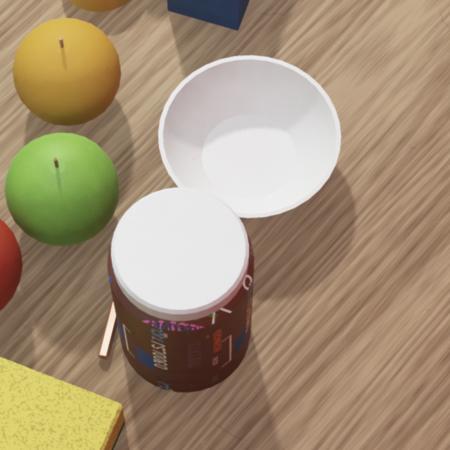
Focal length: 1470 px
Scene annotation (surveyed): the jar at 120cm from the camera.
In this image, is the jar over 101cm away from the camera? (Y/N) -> Y
